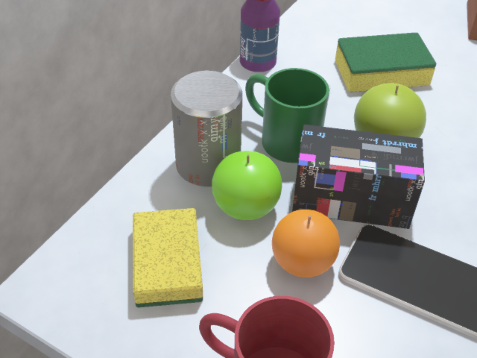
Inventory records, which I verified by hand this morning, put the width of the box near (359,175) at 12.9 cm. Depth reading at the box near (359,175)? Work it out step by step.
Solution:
True span ≈ 12.9 cm (from the question)
Edges: (297, 169), (423, 184)
Apparent span = √((423 - 297)² + (184 - 169)²) = 127 px
Focal length ≈ 650 px
Distance = focal length × true span / apparent span = 650 × 12.9 / 127 = 66.0 cm
